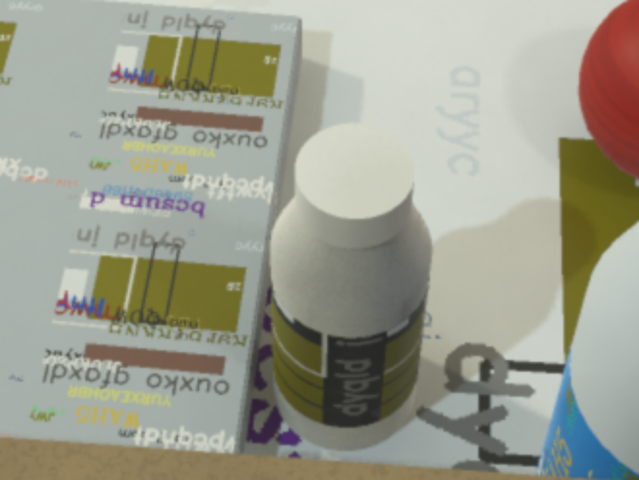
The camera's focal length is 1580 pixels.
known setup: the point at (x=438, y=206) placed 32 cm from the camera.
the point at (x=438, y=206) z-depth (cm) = 32
